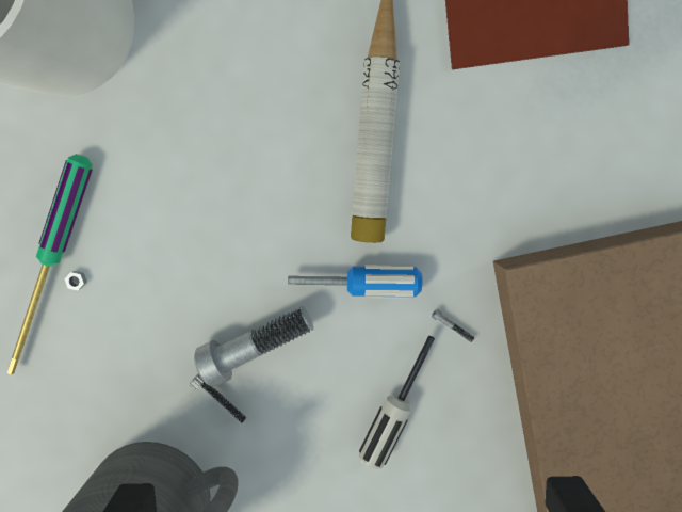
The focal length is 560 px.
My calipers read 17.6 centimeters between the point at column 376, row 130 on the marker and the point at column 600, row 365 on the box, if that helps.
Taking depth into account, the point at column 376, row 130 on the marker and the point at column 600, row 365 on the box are 17.6 centimeters apart.
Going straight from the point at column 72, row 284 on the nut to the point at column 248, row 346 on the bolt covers 11 centimeters.
